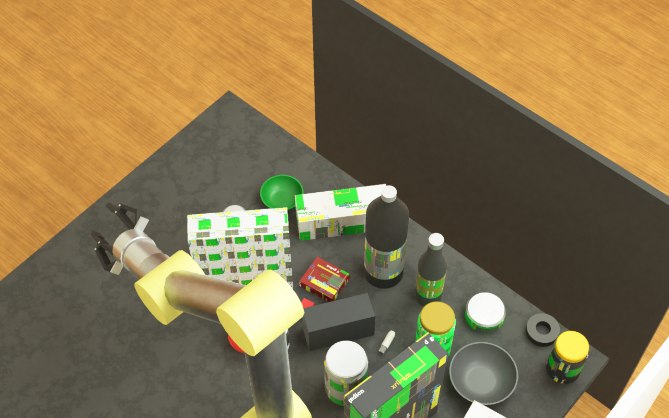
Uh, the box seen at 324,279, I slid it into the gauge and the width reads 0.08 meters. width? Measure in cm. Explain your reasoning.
Real size = 8.0 cm (as stated)
Answer: 8.0 cm
